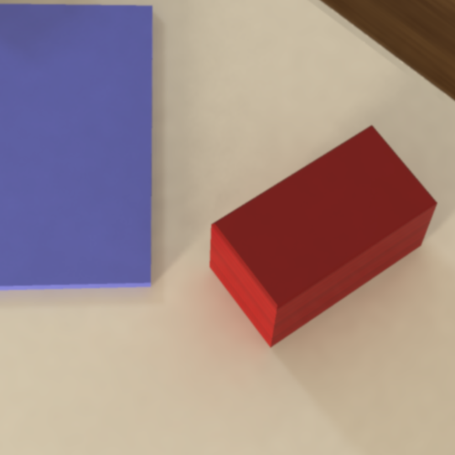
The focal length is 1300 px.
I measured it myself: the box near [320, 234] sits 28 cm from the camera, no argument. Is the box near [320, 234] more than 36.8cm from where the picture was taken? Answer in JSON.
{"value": false}
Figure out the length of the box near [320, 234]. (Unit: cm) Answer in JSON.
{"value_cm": 4.8}
